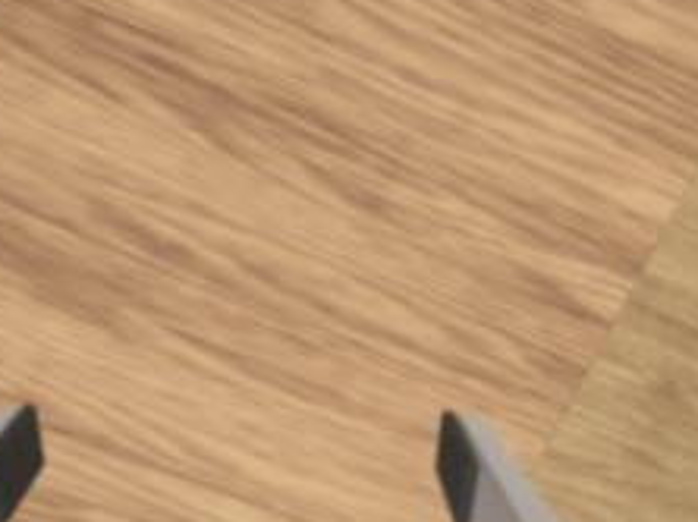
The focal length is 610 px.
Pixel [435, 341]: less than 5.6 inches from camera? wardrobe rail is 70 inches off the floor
No.
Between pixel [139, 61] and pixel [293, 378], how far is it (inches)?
Roughly 3.7 inches.
